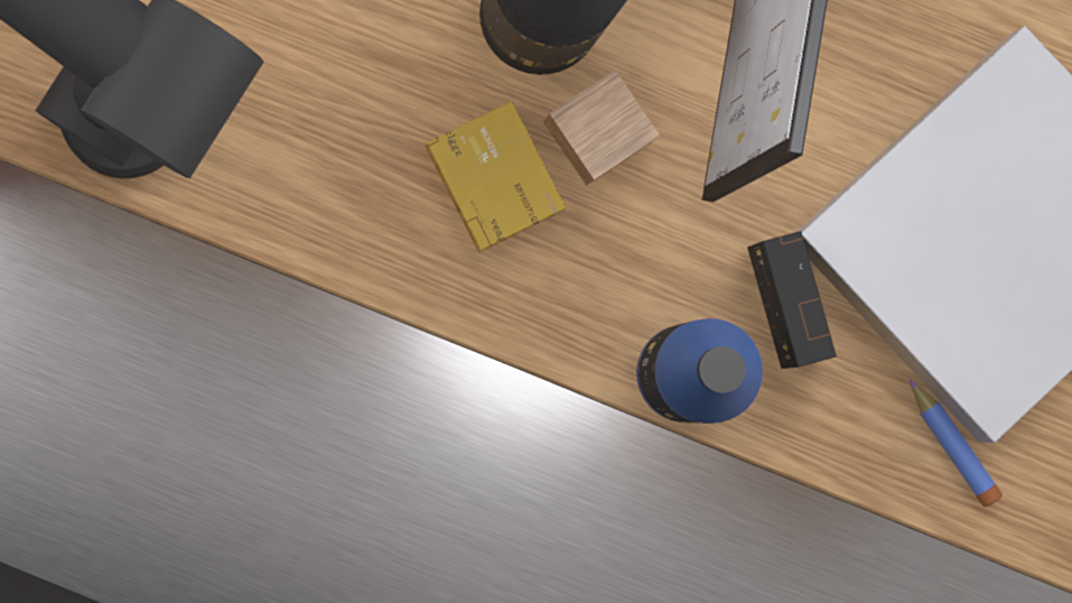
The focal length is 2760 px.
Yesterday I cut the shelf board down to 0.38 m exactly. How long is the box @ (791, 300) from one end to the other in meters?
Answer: 0.09 m
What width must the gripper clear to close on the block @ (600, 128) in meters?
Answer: 0.06 m
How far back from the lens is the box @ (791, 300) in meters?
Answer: 1.9 m
